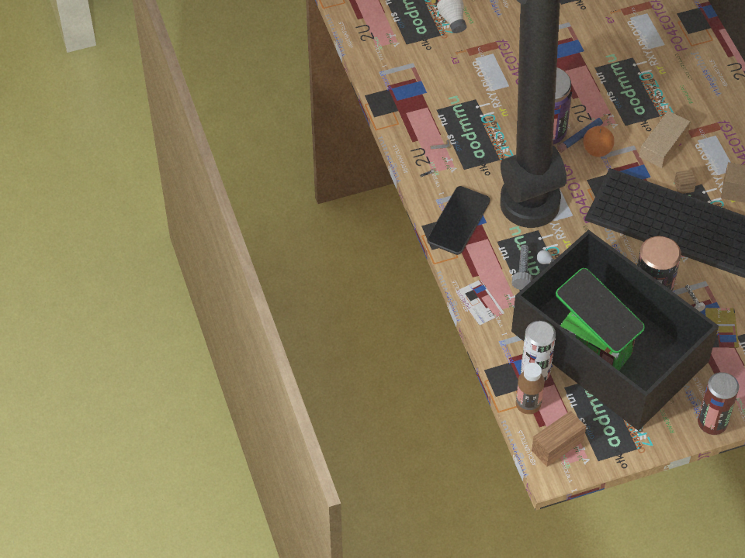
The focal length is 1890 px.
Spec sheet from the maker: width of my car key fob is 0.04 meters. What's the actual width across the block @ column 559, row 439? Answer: Roughly 0.06 meters.
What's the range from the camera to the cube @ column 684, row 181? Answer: Roughly 3.6 meters.
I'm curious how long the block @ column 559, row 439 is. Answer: Roughly 0.1 meters.
